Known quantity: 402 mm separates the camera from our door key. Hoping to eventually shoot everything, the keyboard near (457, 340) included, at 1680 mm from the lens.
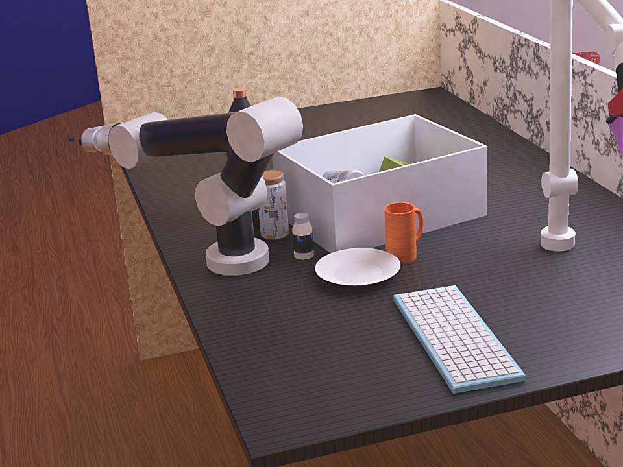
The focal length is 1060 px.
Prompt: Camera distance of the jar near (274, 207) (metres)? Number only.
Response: 2.37

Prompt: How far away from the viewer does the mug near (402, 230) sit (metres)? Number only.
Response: 2.22

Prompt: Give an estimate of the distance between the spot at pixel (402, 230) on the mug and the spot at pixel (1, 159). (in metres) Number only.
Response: 3.73

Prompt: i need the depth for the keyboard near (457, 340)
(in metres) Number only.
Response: 1.91

